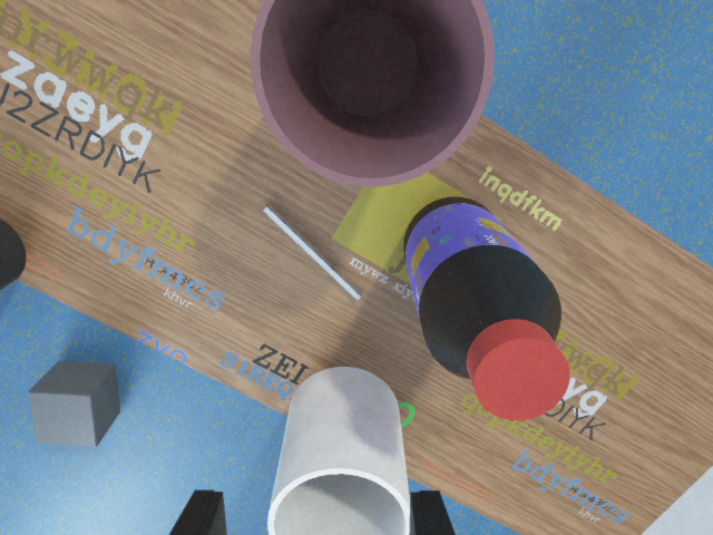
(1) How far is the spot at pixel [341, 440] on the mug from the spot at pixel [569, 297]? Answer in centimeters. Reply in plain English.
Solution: Looks like 15.1cm.
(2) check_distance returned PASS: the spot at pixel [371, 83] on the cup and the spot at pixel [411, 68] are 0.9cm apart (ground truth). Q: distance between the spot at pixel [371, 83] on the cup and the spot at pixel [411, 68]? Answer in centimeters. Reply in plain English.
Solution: I get 0.9cm.
